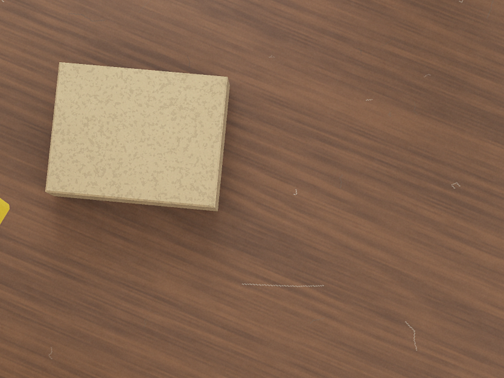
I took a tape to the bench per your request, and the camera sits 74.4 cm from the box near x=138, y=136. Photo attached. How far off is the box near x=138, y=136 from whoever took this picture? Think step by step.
Distance ≈ 74.4 cm, as given
There's nothing to calculate: the depth is 74.4 cm.
